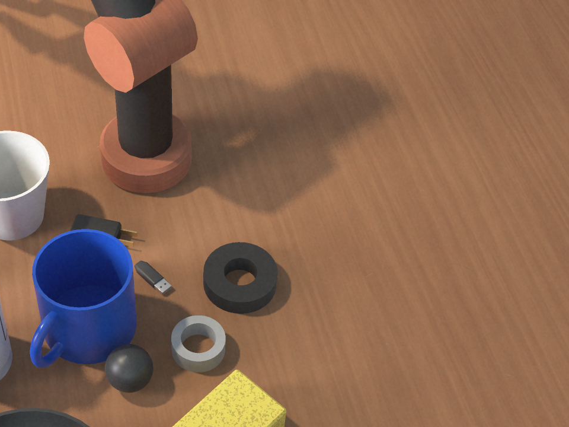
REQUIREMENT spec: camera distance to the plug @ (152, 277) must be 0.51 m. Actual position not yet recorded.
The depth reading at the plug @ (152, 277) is 1.059 m.
